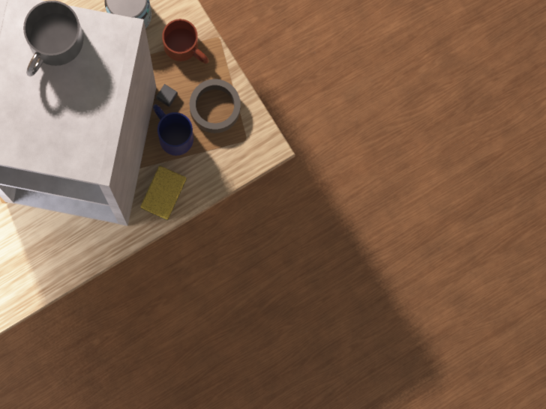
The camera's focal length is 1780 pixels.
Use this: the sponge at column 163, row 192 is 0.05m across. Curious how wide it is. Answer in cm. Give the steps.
Real size = 5.0 cm (from the question)
So the width is 5.0 cm.
